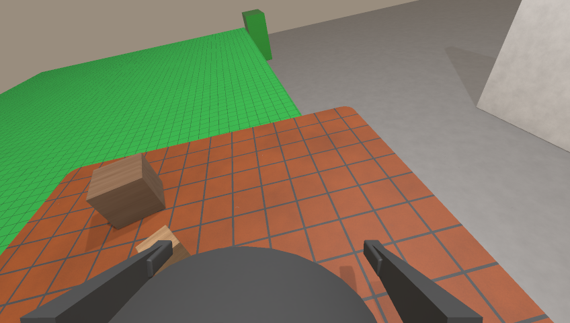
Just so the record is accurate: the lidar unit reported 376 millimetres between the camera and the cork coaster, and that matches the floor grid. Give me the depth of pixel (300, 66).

2601 millimetres

